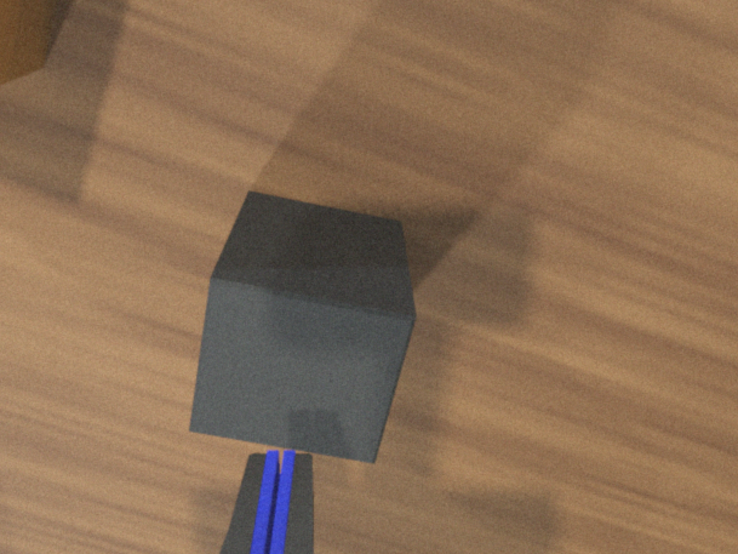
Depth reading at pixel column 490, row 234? About 0.171 metres
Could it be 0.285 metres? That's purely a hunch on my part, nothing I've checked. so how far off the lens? About 0.171 metres
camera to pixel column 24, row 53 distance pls About 0.14 metres
